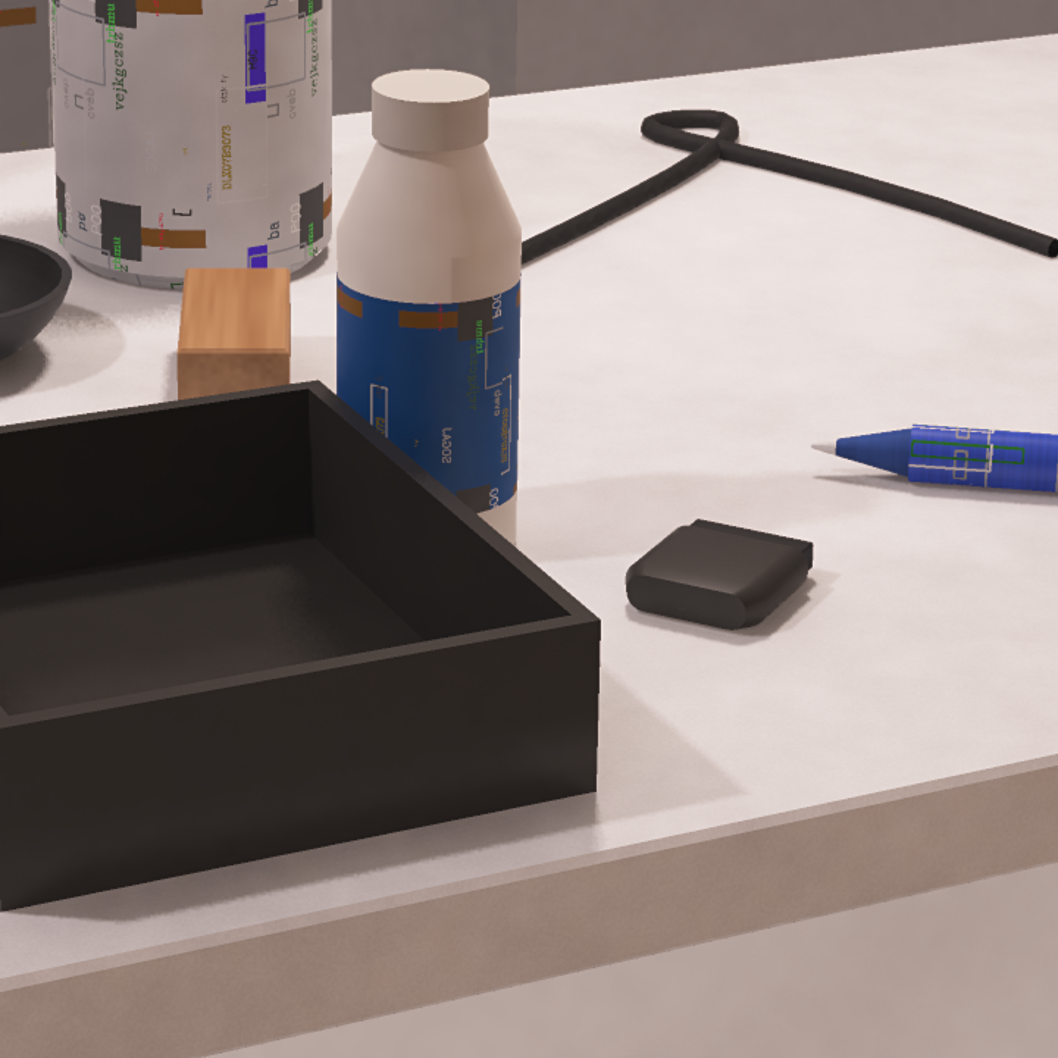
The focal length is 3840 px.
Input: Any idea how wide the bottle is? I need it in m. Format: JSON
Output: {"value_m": 0.047}
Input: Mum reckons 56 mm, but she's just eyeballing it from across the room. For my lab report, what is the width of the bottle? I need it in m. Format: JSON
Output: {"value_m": 0.047}
